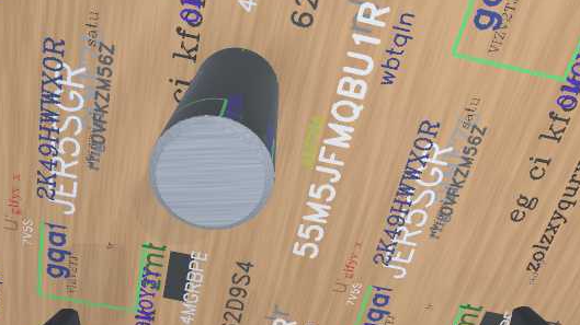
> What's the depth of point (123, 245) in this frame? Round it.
40 cm.
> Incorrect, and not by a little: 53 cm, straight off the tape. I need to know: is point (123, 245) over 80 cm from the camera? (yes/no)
No.
